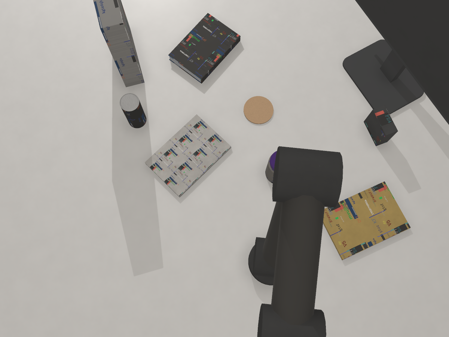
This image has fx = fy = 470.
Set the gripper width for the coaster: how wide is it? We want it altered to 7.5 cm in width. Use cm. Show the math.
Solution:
Distance ~ 140.8 cm
Edges: (243, 110), (273, 110)
Size in pixels = 273 - 243 = 30 px
Actual size = distance * size in pixels / focal length = 140.8 * 30 / 470 = 9.0 cm
